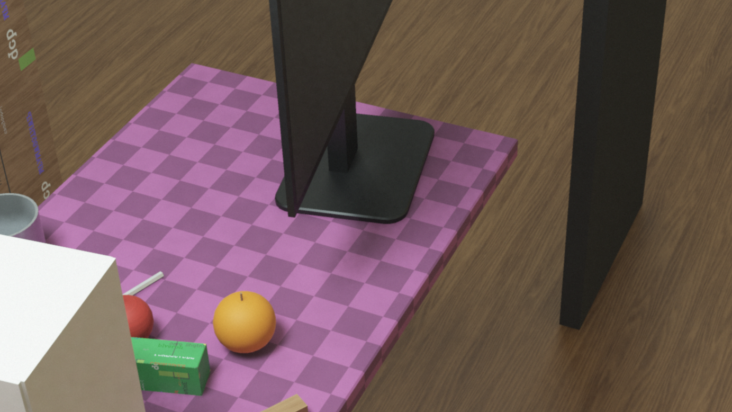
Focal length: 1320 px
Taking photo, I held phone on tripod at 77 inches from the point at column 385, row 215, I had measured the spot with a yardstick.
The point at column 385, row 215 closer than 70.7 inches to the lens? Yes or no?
No.
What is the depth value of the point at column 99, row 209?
Around 79.1 inches.
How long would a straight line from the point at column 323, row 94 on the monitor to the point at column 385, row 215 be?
Around 9.9 inches.
